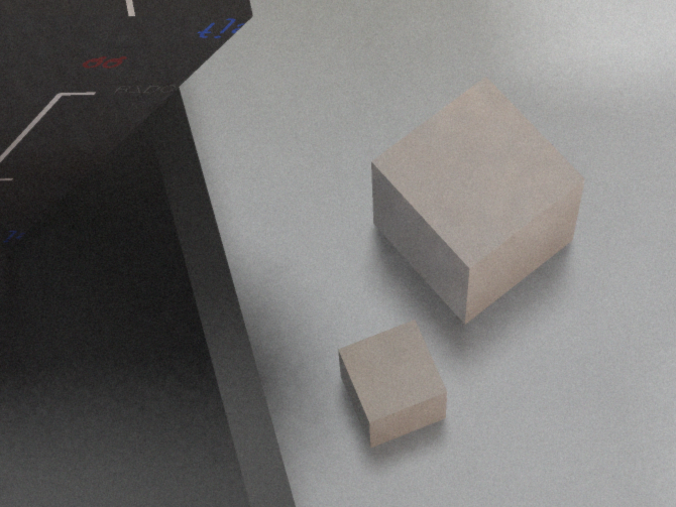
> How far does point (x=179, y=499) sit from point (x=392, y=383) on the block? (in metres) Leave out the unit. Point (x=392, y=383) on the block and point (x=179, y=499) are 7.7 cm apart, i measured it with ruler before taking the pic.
0.077
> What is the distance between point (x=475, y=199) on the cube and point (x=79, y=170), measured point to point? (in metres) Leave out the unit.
0.121
